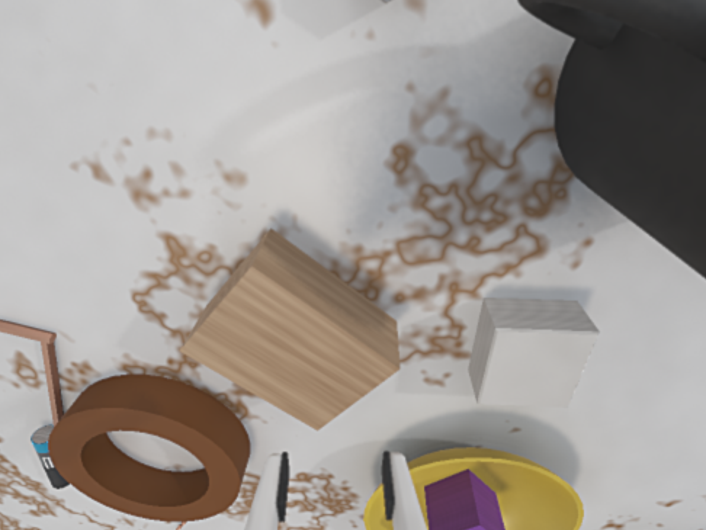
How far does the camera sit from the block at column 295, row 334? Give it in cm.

16.5

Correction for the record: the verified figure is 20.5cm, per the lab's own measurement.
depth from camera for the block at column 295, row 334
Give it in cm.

20.5

